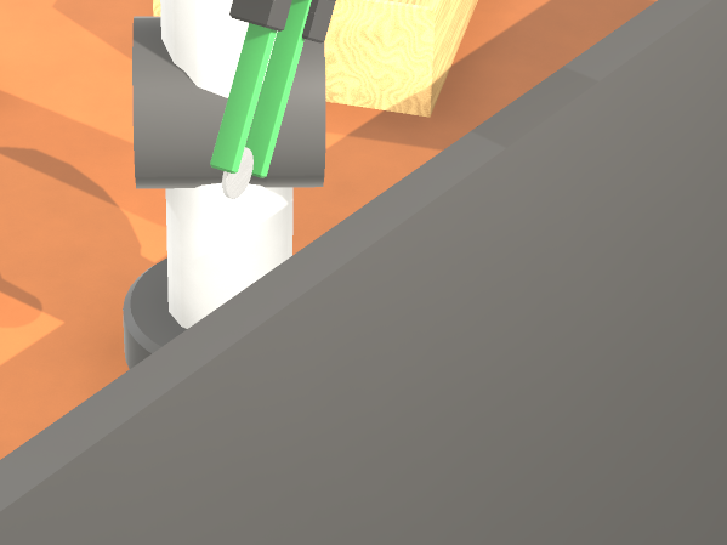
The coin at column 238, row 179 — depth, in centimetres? ~91.4 cm
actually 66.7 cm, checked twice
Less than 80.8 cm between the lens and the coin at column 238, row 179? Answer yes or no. Yes
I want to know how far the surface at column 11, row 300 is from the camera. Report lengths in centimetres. ~100.9 cm
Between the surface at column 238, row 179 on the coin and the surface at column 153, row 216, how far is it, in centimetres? ~39.7 cm
